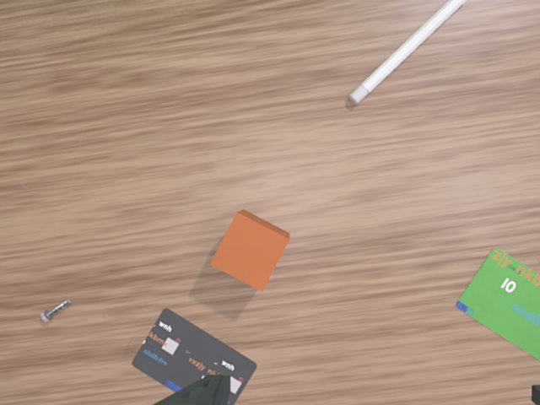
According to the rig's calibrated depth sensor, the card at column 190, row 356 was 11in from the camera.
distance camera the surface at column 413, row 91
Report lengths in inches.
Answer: 10.5
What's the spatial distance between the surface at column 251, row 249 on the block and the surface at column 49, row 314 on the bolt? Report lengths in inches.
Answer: 5.8
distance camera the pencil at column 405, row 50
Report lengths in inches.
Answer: 10.2
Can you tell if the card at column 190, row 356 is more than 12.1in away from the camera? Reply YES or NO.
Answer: NO.
